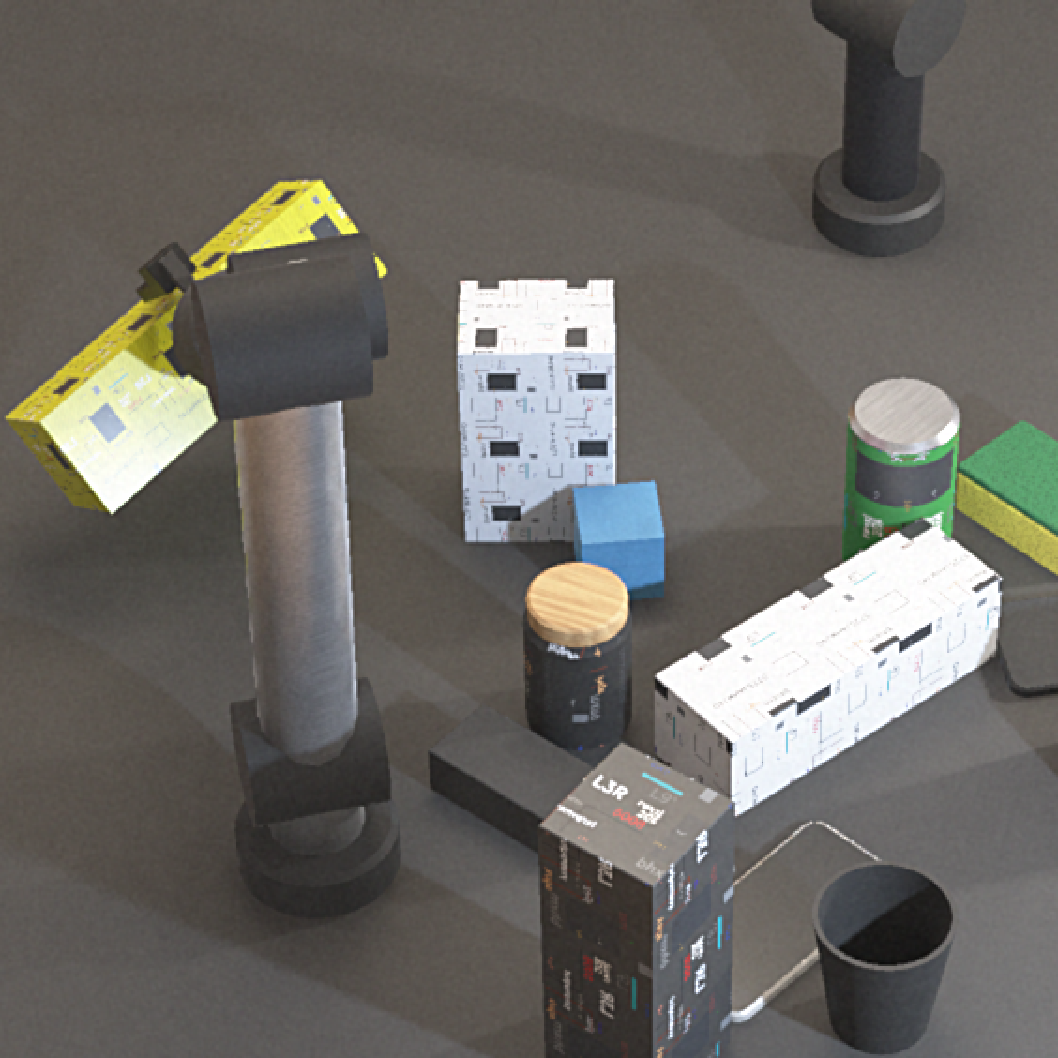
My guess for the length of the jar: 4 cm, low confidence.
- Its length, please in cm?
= 11
